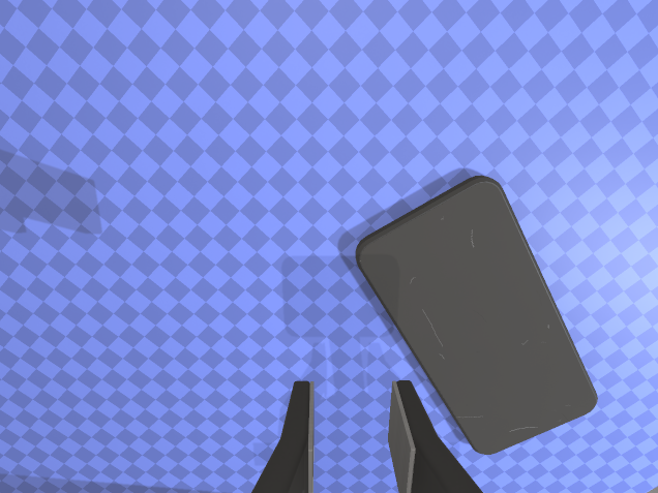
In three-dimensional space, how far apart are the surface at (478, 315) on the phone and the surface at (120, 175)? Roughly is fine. About 18 cm.
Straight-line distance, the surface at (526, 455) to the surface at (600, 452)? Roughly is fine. About 4 cm.
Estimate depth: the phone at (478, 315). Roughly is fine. About 19 cm.
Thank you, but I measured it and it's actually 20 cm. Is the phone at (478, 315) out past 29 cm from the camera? Nope.
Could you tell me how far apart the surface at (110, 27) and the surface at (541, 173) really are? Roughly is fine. About 20 cm.
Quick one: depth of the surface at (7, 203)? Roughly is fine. About 19 cm.
